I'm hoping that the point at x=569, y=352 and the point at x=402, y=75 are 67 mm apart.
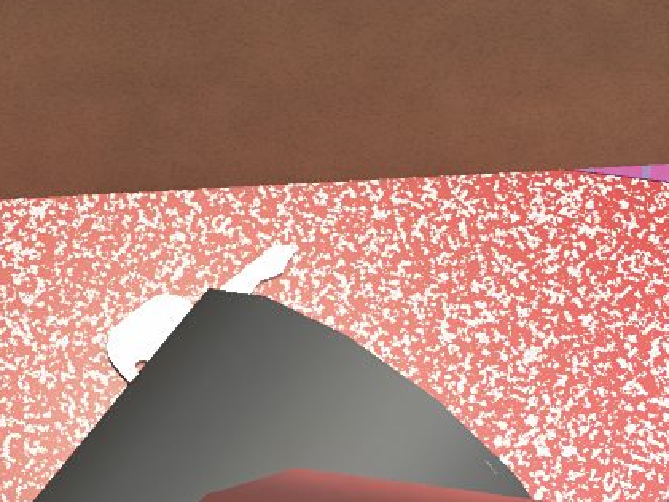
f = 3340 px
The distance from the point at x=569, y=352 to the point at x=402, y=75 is 89 mm.
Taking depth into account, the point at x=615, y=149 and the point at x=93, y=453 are 230 mm apart.
